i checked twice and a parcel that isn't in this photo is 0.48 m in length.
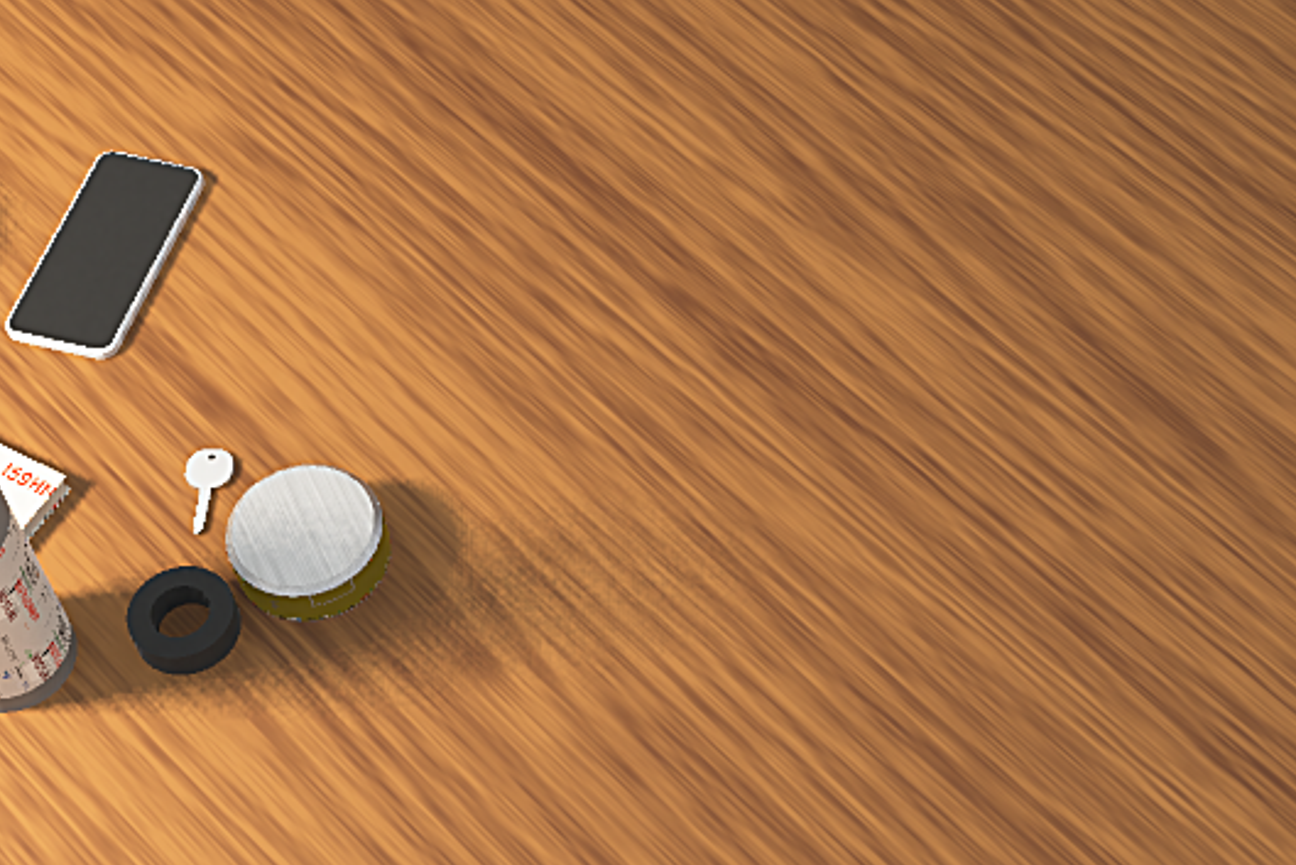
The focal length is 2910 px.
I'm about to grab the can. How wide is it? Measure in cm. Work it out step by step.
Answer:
Depth ≈ 157.6 cm
Endpoints: (232, 568), (383, 518)
Apparent size = √((383 − 232)² + (568 − 518)²) = 159 px
Actual size = depth × apparent size ÷ focal length = 157.6 × 159 ÷ 2910 = 8.6 cm
